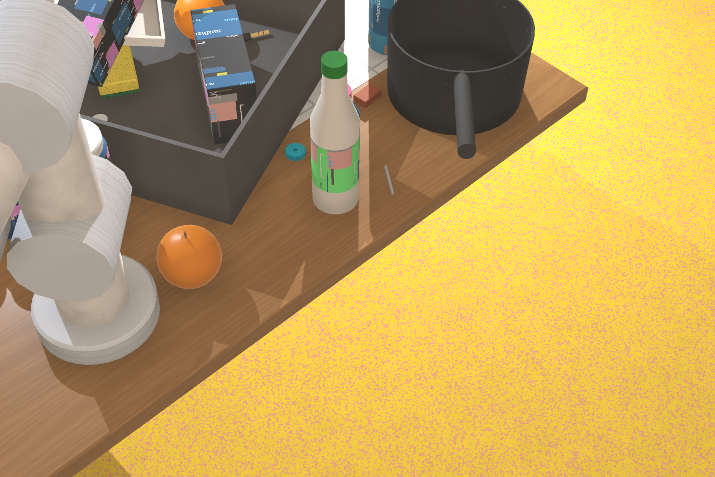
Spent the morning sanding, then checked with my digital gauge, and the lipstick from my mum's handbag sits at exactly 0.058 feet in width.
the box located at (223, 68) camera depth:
4 feet.
